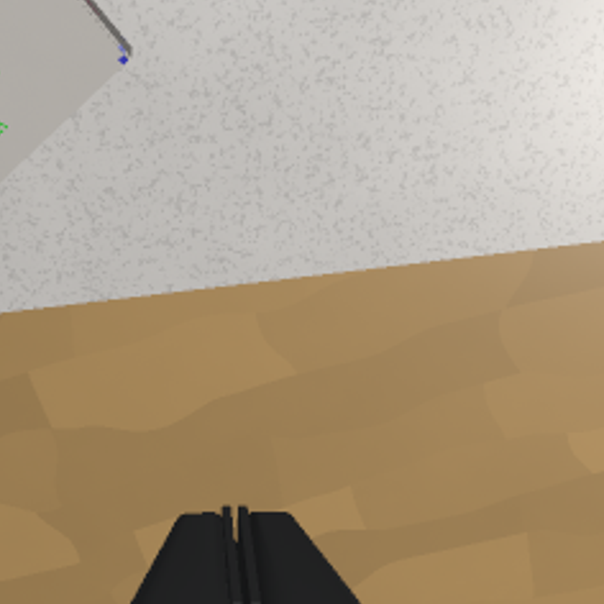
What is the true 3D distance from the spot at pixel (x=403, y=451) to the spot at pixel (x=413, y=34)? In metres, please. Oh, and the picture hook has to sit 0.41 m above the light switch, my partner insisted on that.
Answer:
about 0.169 m
